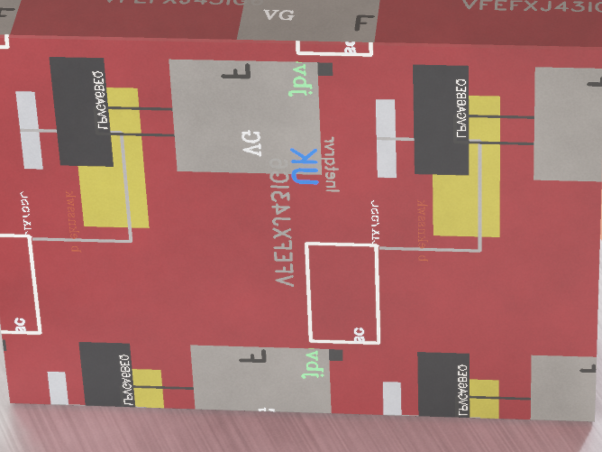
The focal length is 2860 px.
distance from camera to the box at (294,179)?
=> 41.9 inches
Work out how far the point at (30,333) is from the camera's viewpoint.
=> 44.1 inches
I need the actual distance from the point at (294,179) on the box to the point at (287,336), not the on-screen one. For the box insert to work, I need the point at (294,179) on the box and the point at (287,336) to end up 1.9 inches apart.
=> 2.9 inches
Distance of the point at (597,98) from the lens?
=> 40.6 inches
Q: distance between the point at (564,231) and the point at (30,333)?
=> 8.4 inches
